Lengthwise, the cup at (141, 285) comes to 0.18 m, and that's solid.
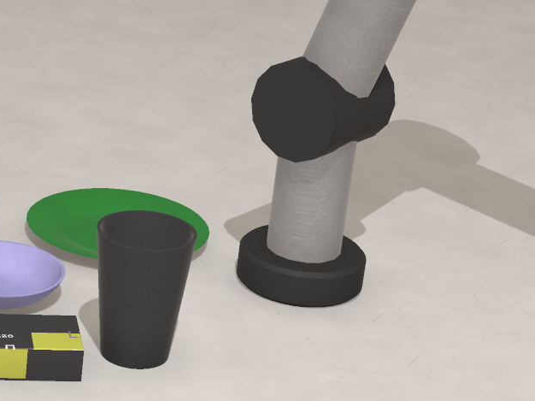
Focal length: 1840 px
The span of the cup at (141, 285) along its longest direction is 0.18 m.
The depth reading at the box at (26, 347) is 2.02 m.
